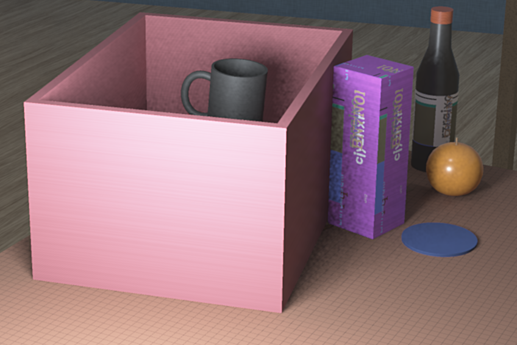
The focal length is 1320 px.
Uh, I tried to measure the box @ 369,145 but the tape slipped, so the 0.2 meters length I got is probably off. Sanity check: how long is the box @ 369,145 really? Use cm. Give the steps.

Depth ~ 165.8 cm
Opposite edges: (363, 236), (374, 56)
Span in the image = sqrt((374 - 363)**2 + (236 - 56)**2) = 180 px
Actual span = depth * span in the image / focal length = 165.8 * 180 / 1320 = 22.6 cm
